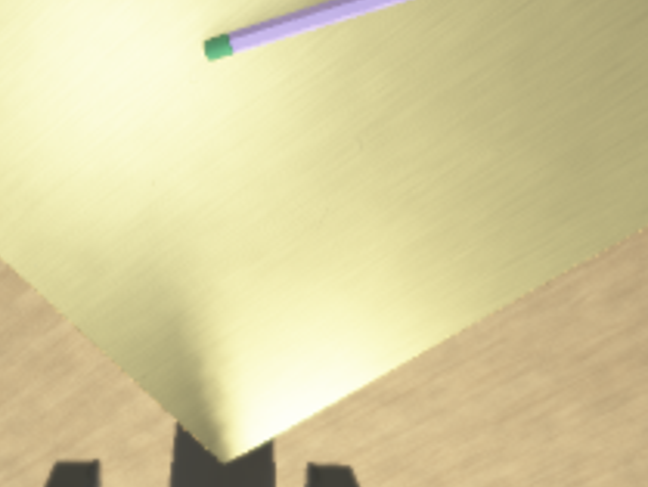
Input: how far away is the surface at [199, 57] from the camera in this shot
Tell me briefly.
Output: The surface at [199, 57] sits about 35.2 cm away.
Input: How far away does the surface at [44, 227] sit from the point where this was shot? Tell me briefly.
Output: Around 38.7 cm.
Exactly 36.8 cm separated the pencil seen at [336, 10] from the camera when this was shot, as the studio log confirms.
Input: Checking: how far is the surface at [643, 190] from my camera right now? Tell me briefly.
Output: The depth is 44.7 cm.
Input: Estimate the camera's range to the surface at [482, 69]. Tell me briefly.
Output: Depth: 40.2 cm.
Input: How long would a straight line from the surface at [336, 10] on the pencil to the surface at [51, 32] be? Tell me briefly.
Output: It comes to 14.4 cm.
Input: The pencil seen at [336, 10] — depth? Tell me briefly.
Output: It's 36.8 cm.
